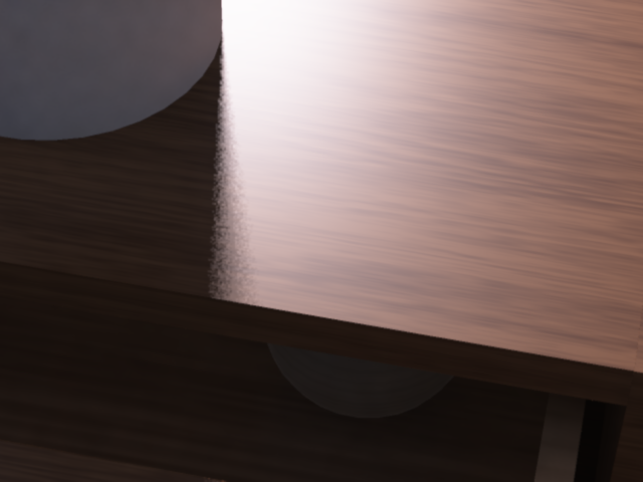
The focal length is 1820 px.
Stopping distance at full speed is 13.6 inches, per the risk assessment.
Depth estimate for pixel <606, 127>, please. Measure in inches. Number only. 15.9
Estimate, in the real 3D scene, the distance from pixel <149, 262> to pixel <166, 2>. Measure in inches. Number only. 2.2
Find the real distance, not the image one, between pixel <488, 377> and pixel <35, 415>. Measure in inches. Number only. 6.8
